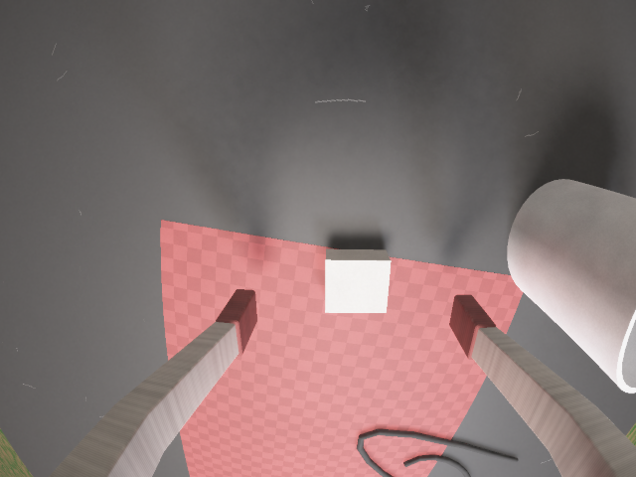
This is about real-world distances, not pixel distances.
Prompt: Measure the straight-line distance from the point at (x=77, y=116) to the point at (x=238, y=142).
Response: 11.4 centimeters

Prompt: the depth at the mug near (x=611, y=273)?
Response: 9.1 centimeters

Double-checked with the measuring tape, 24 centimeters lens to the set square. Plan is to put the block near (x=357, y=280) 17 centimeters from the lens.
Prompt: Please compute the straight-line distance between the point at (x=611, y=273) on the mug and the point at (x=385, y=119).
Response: 12.7 centimeters

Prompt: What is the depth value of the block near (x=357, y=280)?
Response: 16.7 centimeters

